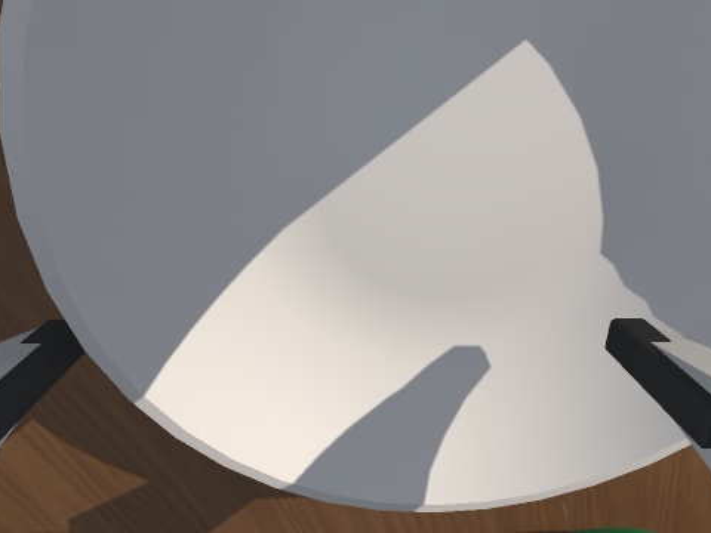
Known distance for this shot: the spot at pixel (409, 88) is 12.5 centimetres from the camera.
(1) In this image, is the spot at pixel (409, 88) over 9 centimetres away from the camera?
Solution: yes
